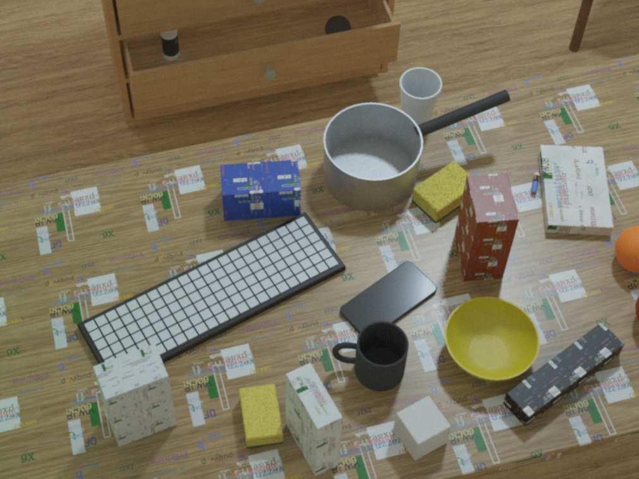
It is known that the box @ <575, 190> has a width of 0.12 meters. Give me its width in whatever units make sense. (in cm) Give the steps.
True size ≈ 12.0 cm, as given
No estimate is needed, so the answer is 12.0 cm.
